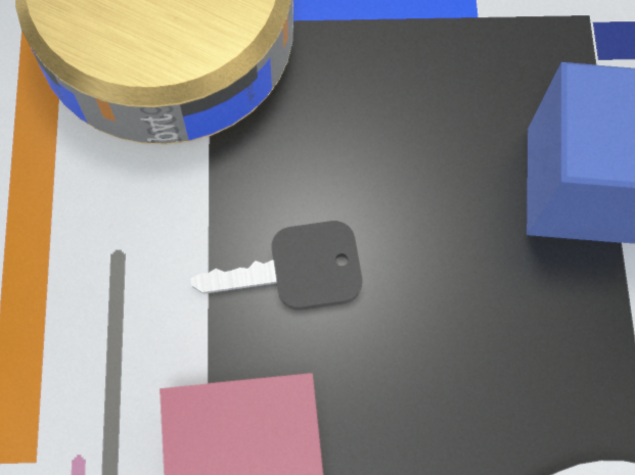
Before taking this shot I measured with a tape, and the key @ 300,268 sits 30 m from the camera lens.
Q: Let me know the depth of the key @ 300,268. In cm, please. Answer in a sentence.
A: I think there's been a mix-up: it looks like 29.9 cm, not 30 m.
